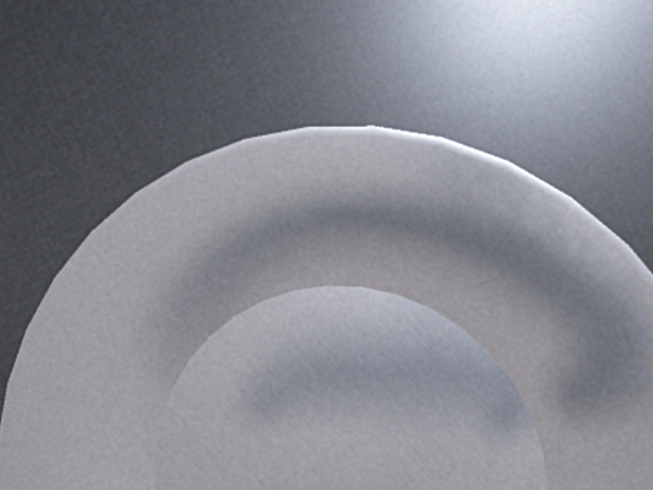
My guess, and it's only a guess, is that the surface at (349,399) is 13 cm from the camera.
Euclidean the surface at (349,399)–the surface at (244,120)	10.7 cm.
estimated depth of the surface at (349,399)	18.8 cm.
